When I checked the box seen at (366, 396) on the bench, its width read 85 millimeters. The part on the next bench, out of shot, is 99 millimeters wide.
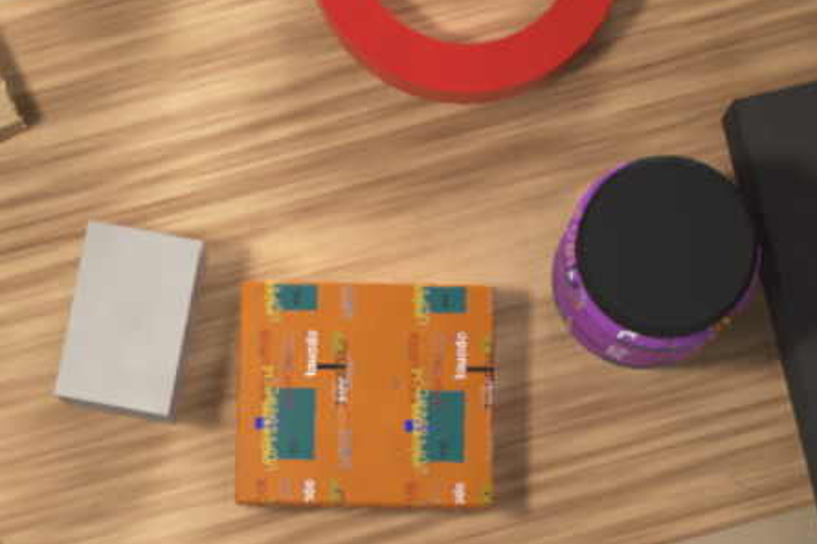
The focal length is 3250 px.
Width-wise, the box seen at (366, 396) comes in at 85 millimeters.
